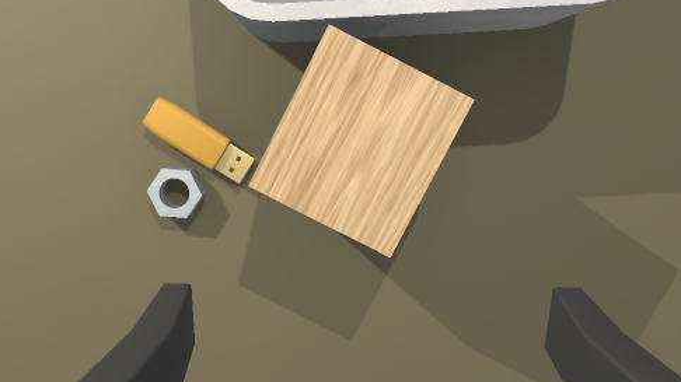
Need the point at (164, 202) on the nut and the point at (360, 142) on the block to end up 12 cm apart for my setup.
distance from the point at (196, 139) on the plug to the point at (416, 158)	9.8 cm
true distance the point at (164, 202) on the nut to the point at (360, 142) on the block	10.1 cm
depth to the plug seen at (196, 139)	27.8 cm
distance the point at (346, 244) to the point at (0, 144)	14.9 cm
